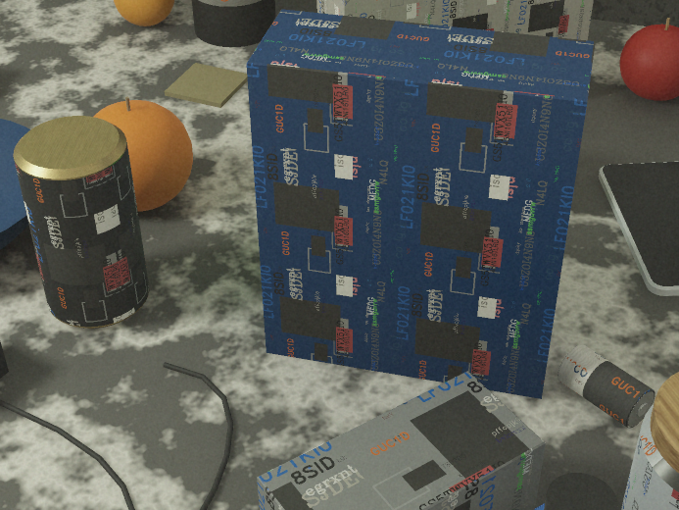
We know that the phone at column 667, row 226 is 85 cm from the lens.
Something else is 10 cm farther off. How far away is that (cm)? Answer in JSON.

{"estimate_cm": 95}

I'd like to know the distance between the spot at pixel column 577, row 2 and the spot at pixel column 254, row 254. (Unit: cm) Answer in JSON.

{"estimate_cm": 36}

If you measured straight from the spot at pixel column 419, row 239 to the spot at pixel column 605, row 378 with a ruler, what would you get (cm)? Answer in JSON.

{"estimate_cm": 15}

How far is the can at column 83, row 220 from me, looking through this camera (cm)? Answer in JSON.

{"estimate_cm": 71}

